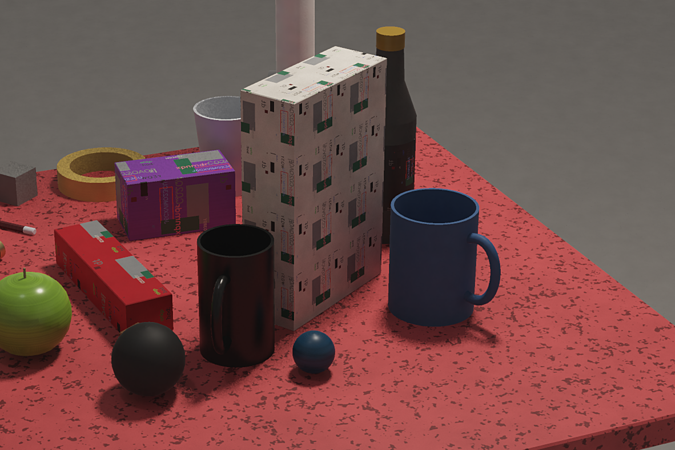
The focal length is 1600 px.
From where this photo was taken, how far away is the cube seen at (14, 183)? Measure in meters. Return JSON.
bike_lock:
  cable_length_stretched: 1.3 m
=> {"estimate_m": 1.81}
